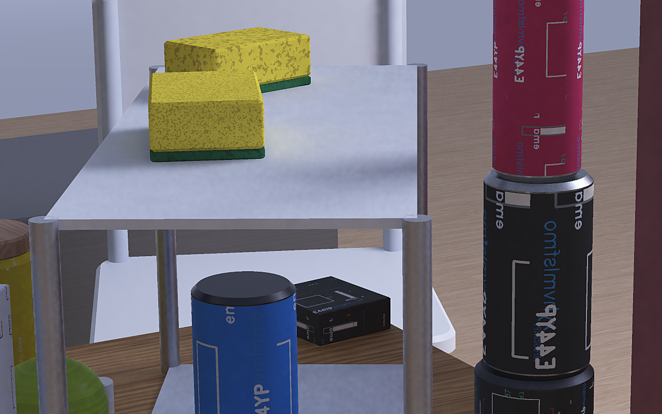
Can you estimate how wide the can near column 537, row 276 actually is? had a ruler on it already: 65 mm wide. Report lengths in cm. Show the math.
Actual span ~ 6.5 cm (from the question)
So the width is 6.5 cm.
